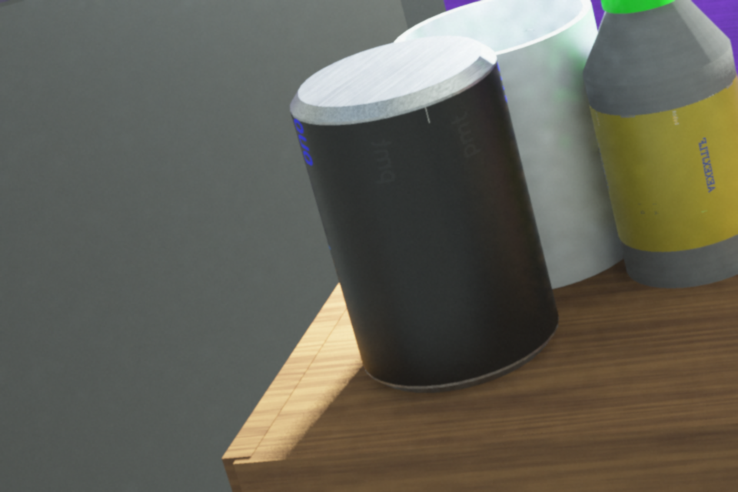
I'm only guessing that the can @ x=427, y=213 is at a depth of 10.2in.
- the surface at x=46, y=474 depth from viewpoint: 89.2in
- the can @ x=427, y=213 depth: 25in
